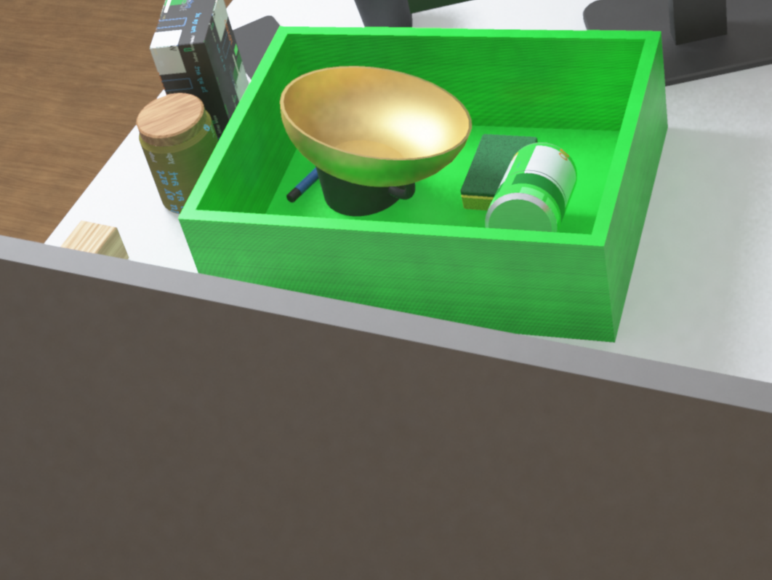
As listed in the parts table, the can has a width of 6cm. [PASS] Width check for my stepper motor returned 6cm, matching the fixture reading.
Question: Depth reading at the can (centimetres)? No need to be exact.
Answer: Depth: 132cm.

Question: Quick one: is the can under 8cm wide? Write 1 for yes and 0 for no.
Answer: 1

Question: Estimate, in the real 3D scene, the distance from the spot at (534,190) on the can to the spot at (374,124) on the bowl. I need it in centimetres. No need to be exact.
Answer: Straight line: 20cm.

